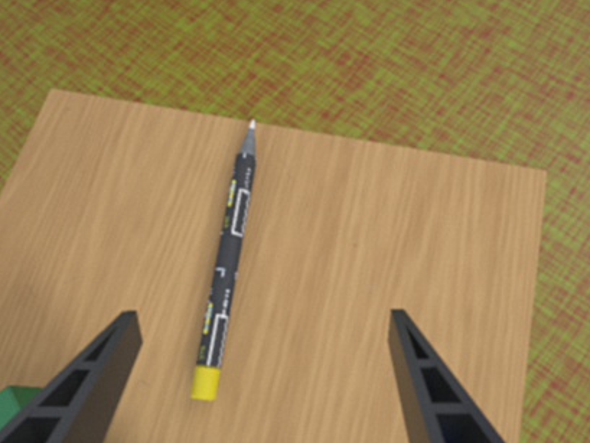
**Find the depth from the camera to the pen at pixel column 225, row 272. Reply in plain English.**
The camera is 202 mm from the pen at pixel column 225, row 272.

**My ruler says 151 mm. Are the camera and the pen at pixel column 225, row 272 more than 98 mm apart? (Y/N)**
Y

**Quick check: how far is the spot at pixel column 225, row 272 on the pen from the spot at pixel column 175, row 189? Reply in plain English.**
It comes to 40 mm.

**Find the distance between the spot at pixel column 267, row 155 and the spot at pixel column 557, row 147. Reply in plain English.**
I get 98 mm.

